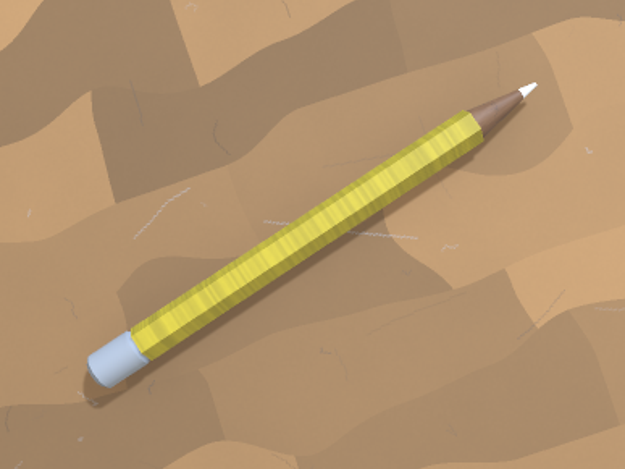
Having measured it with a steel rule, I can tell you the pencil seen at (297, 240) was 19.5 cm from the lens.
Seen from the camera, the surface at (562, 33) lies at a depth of 20.6 cm.
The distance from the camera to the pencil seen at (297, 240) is 19.5 cm.
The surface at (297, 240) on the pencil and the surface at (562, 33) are 9.6 cm apart.
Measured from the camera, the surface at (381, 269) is 20.2 cm away.
